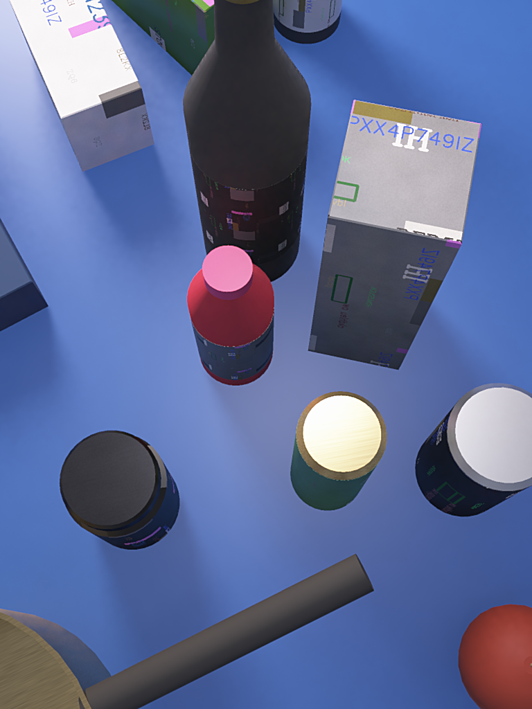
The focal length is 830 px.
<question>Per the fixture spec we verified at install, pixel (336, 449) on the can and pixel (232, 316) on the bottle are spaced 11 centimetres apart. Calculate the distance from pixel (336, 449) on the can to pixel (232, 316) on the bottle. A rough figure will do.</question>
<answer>11 centimetres</answer>
